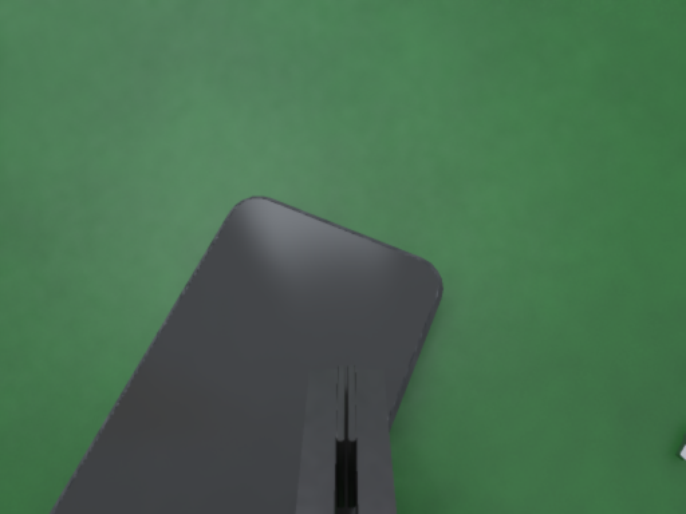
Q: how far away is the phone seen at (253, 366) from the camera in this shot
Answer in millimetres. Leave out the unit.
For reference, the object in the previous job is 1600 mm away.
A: 142
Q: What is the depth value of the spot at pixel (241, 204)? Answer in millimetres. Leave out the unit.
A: 163
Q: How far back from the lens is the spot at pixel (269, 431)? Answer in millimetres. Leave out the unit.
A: 135
